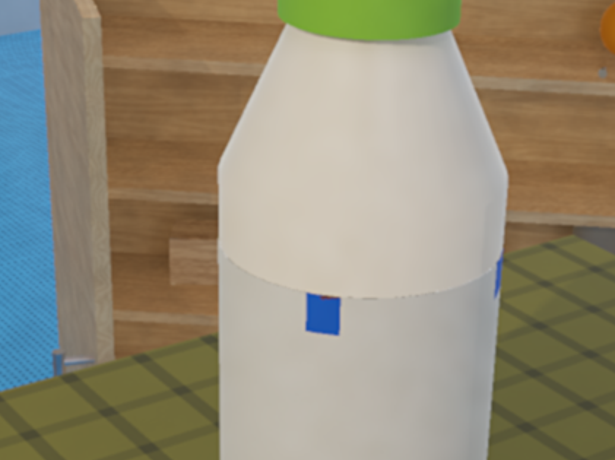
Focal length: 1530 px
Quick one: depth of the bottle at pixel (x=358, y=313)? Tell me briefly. Roughly 24.7 cm from the viewpoint.
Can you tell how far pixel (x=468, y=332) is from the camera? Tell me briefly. Approximately 25.7 cm.
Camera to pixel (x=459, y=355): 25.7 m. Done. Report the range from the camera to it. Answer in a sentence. 25.7 m can't be right. It looks like about 25.7 cm.
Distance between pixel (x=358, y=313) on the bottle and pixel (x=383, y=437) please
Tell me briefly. Around 2.4 cm, point to point.
